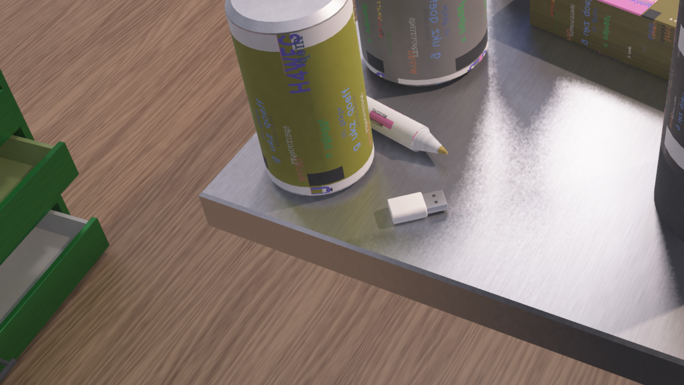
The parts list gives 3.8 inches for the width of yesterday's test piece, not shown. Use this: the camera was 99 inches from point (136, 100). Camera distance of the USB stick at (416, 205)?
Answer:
Roughly 24.6 inches.
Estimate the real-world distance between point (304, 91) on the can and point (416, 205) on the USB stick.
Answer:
Roughly 4.3 inches.
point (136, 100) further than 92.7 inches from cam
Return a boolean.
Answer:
True
